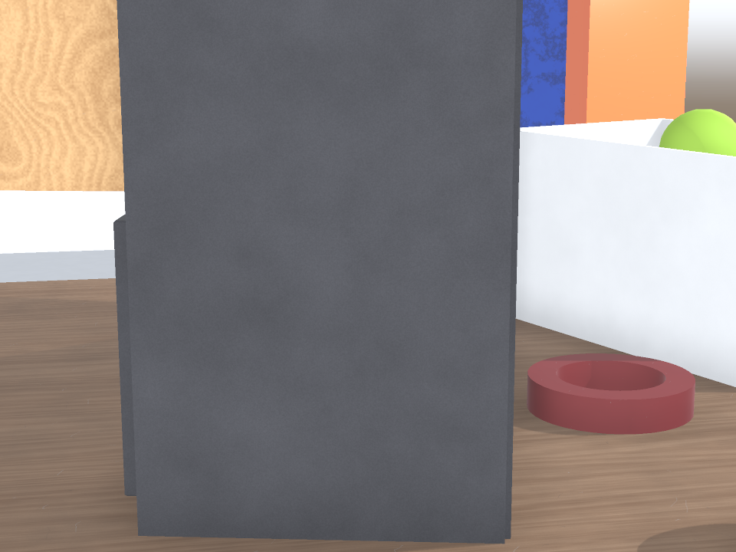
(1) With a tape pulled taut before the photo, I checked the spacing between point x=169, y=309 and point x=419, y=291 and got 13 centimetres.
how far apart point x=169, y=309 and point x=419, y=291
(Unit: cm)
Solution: I get 13 centimetres.
